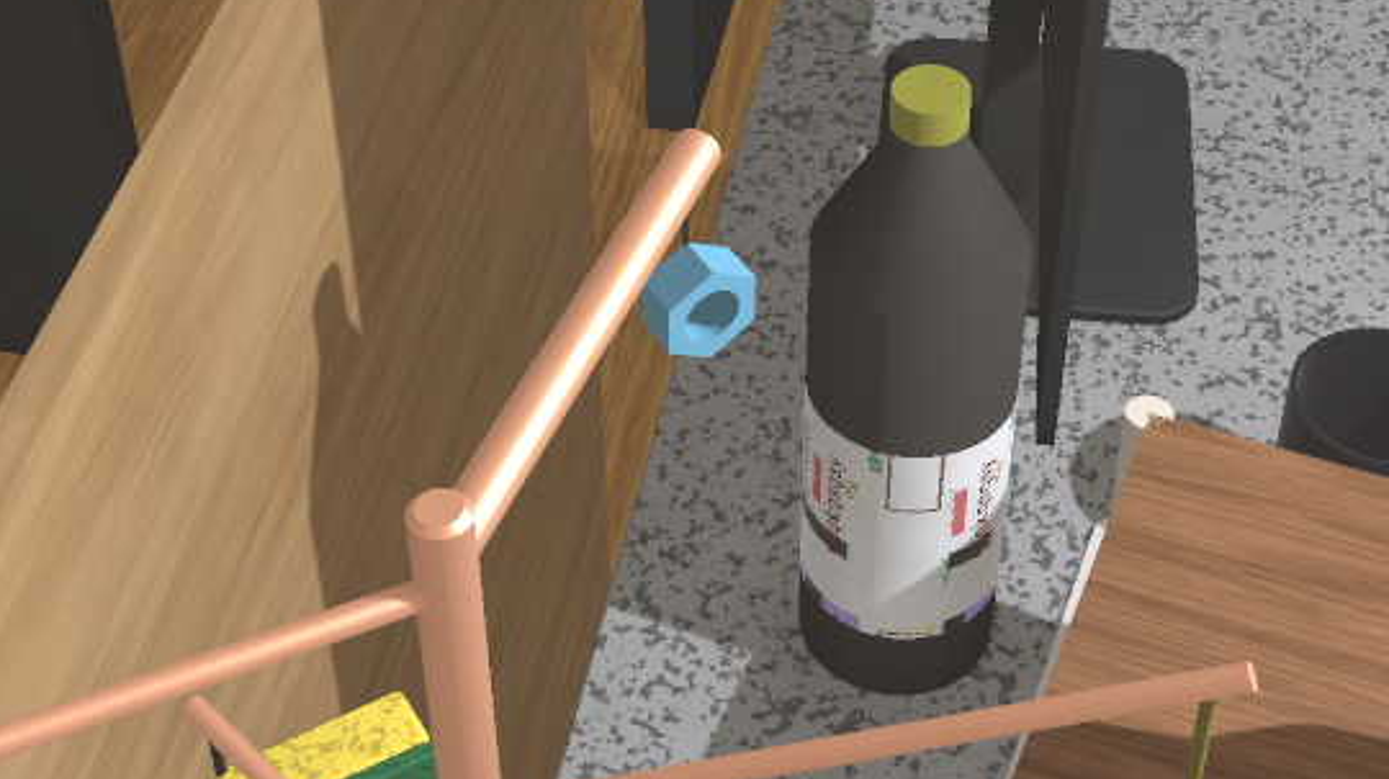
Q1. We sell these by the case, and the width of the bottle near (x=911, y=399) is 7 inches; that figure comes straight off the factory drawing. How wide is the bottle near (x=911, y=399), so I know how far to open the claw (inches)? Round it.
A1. 7 inches

